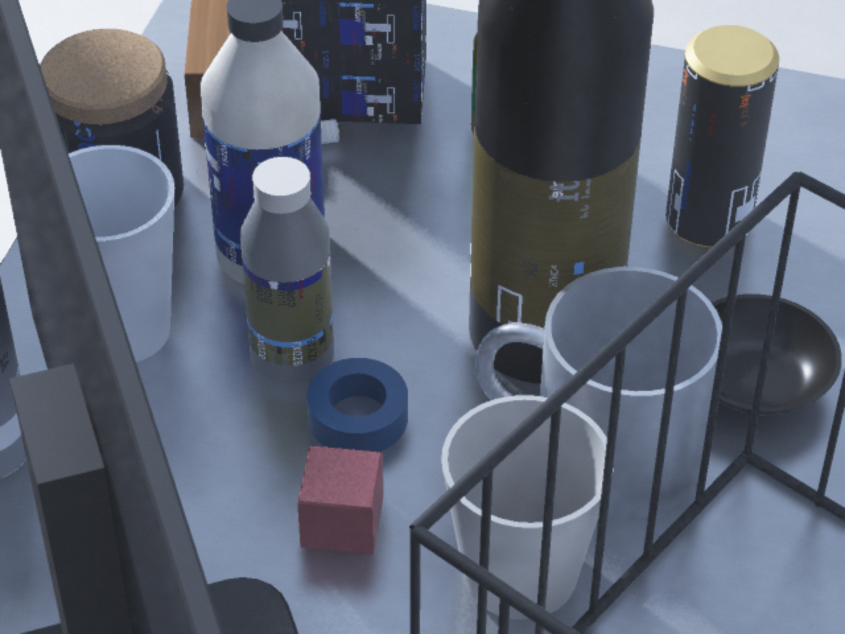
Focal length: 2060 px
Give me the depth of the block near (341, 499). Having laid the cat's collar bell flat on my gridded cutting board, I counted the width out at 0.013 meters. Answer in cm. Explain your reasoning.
Physical size ≈ 4.6 cm
Opposite edges: (298, 495), (382, 503)
Apparent size = sqrt((382 - 298)^2 + (503 - 495)^2) = 84 px
Distance = focal length * physical size / apparent size = 2060 * 4.6 / 84 = 112.8 cm
